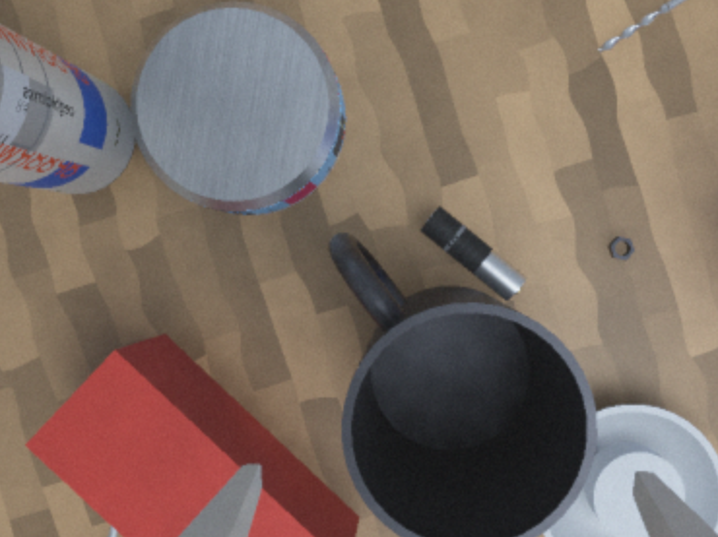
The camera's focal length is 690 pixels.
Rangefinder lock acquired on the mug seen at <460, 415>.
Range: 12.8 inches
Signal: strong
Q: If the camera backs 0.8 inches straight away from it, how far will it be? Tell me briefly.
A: That would be 13.6 inches.
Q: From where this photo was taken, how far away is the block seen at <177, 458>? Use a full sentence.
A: The block seen at <177, 458> has a depth from the camera of 11.1 inches.
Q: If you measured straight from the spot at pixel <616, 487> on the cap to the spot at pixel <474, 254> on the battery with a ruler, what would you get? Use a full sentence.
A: A string stretched from the spot at pixel <616, 487> on the cap to the spot at pixel <474, 254> on the battery would measure 4.8 inches.
